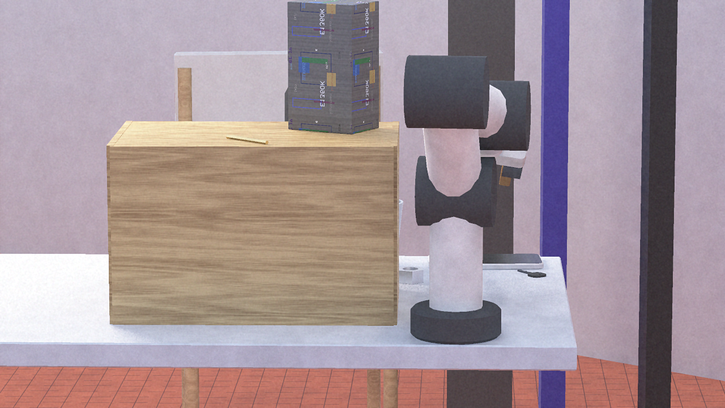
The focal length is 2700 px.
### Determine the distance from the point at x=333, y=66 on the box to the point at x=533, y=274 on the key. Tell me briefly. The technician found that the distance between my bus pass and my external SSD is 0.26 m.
Estimated: 0.44 m.

